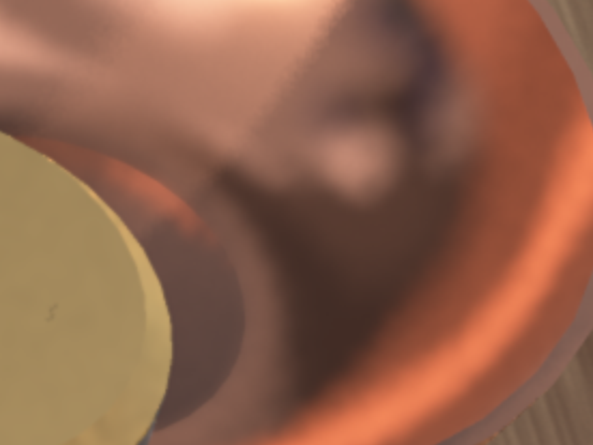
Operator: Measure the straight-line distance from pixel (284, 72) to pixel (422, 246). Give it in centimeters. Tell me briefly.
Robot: Around 4.1cm, point to point.
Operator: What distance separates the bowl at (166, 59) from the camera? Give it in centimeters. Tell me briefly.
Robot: Its depth is about 71.3cm.
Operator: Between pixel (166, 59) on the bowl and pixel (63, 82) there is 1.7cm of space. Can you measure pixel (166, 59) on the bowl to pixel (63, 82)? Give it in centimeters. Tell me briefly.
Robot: Straight line: 1.7cm.
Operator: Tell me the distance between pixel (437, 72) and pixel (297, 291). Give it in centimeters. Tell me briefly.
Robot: Straight line: 4.1cm.
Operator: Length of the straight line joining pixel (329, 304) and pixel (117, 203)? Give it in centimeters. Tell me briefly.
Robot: It comes to 3.7cm.
